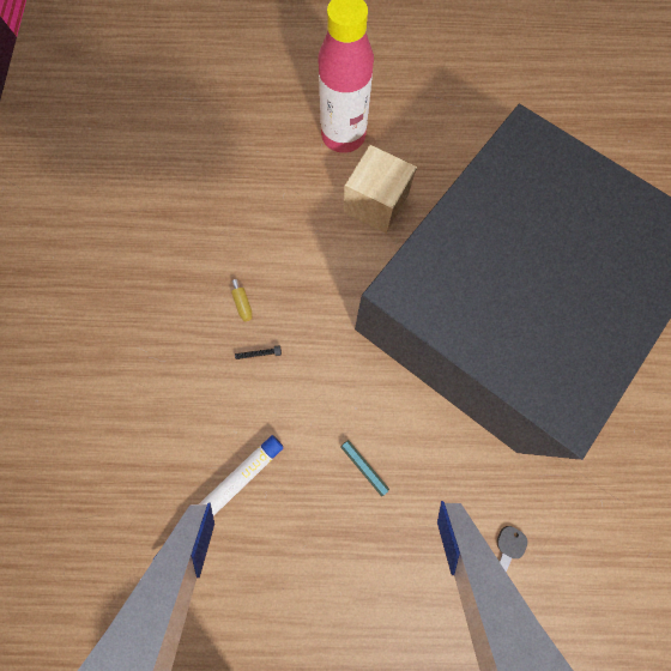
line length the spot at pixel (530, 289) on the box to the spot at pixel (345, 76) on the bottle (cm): 22
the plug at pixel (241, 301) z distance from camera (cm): 37
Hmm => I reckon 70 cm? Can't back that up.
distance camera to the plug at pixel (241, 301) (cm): 37
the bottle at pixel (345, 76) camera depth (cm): 33
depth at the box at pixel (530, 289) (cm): 28
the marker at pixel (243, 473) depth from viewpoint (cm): 33
